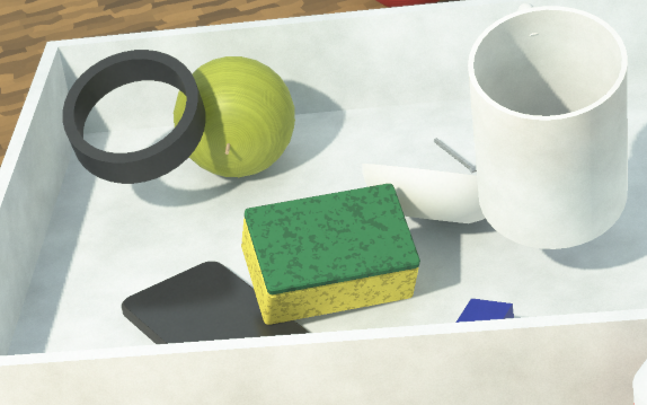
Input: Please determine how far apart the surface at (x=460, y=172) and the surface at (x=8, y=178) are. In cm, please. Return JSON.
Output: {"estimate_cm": 30.1}
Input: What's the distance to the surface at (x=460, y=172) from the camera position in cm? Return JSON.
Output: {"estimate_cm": 145.6}
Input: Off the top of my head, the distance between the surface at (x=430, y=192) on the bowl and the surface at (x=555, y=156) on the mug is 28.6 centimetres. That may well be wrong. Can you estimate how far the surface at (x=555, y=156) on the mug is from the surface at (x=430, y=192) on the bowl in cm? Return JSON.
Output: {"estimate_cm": 12.4}
